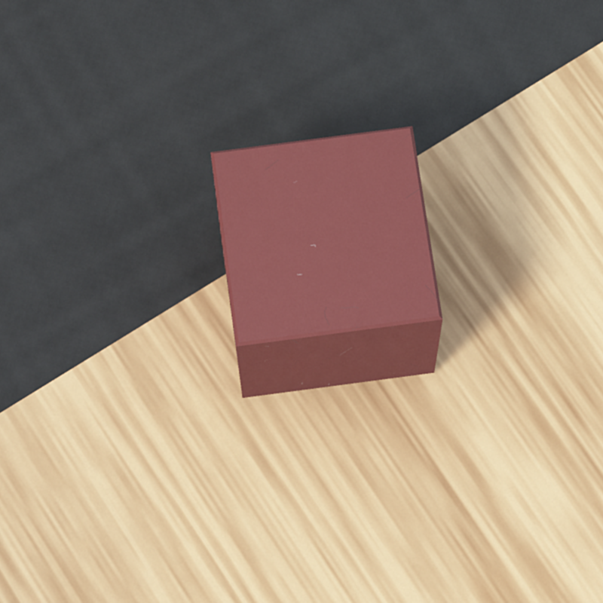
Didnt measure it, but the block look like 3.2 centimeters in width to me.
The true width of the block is 4.1 centimeters.
